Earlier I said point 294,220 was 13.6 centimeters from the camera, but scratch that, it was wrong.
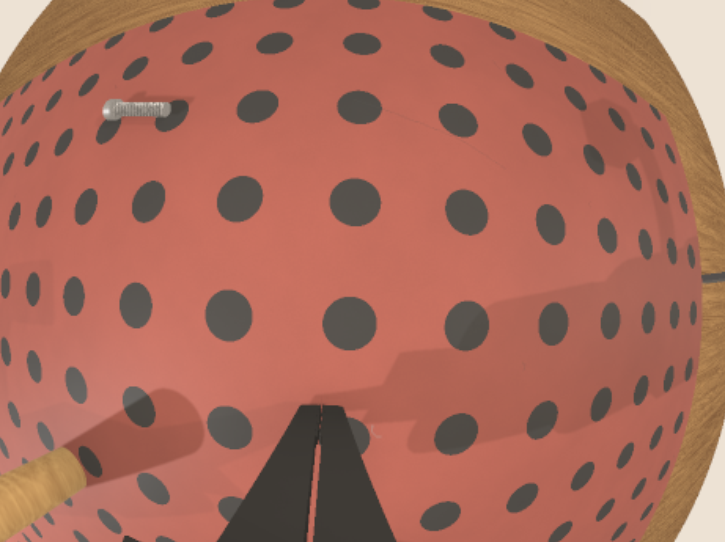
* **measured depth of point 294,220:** 11.1 centimeters
